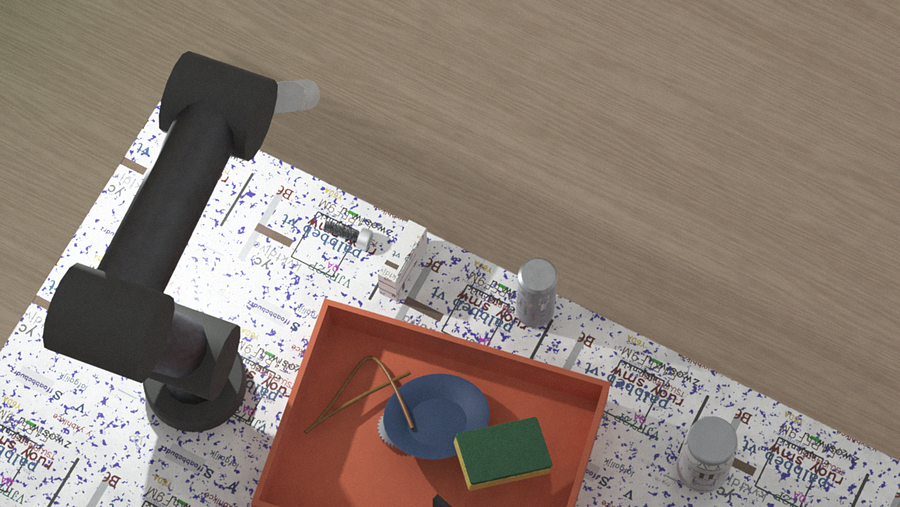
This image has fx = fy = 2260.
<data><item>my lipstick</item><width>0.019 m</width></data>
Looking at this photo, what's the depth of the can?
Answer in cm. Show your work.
Actual size ≈ 5.1 cm
Edge pixels: (517, 291), (555, 294)
Apparent size = √((555 − 517)² + (294 − 291)²) = 38 px
Distance = focal length × actual size / apparent size = 2260 × 5.1 / 38 = 303.3 cm
